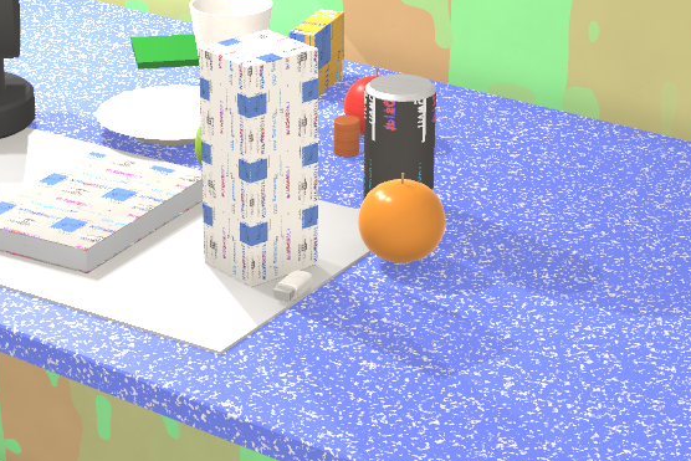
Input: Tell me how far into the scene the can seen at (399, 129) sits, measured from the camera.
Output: 5.8 feet
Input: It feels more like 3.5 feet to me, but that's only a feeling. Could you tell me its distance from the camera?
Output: 5.8 feet
